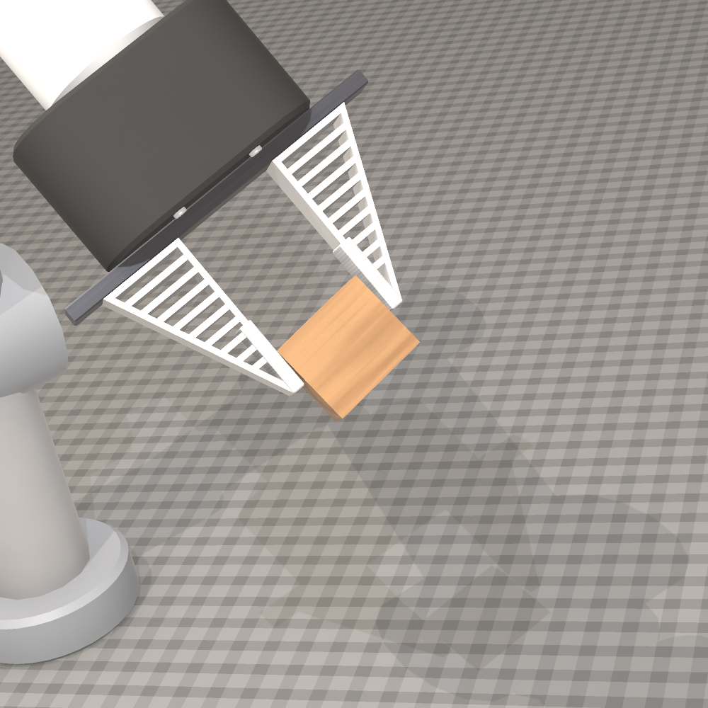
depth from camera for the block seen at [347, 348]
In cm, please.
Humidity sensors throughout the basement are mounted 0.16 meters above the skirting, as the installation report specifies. 61 cm
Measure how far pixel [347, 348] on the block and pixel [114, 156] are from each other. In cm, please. 10.5 cm
